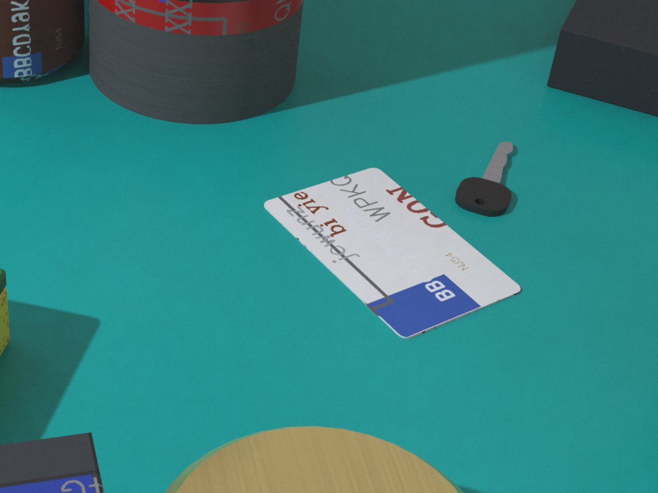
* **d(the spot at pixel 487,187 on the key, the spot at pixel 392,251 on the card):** 6 centimeters.
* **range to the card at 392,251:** 44 centimeters.
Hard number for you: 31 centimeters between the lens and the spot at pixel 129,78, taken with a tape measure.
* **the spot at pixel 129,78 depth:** 31 centimeters.
